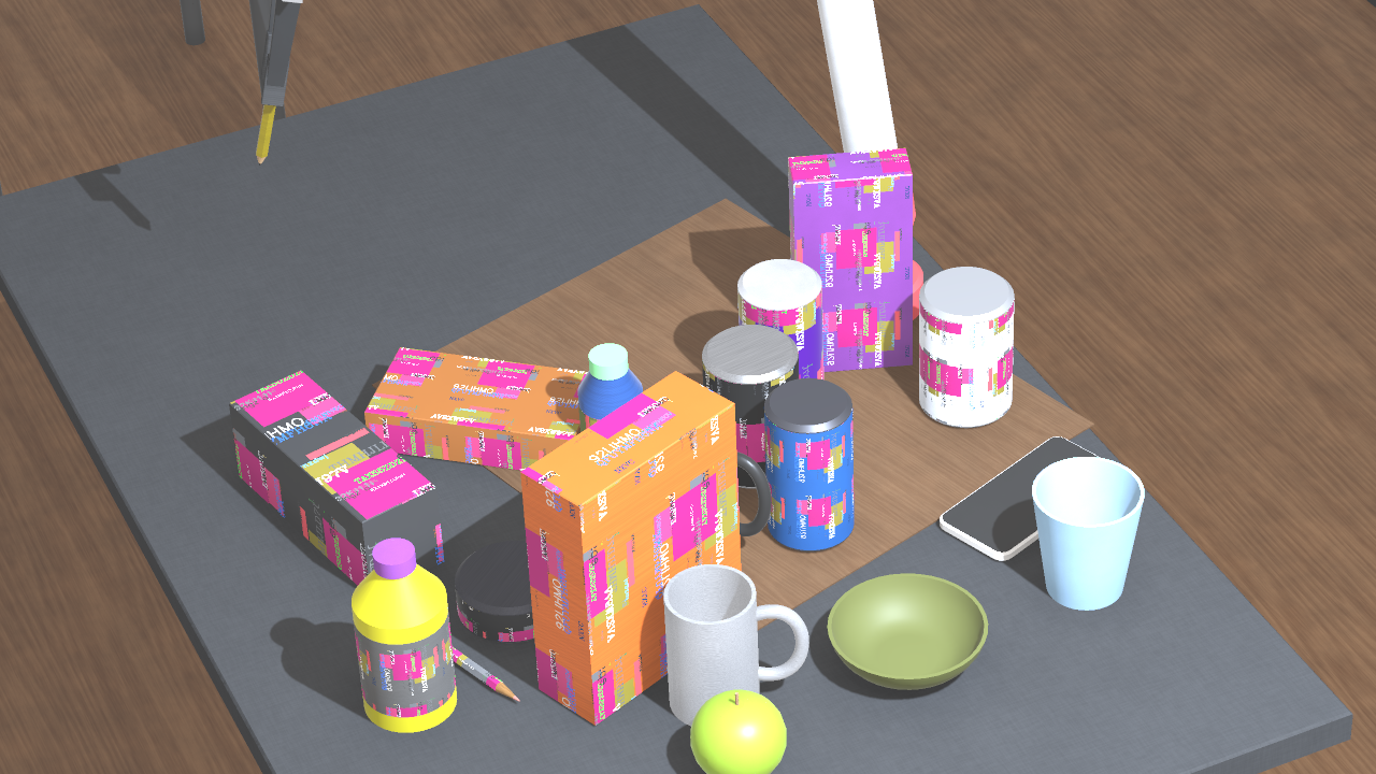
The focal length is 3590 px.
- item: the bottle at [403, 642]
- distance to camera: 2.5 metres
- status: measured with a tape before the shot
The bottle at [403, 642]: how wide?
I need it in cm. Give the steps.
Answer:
Depth ~ 250.0 cm (your figure)
Edge pixels: (356, 640), (449, 630)
Size in the image = sqrt((449 - 356)**2 + (640 - 630)**2) = 94 px
True size = depth * size in the image / focal length = 250.0 * 94 / 3590 = 6.5 cm
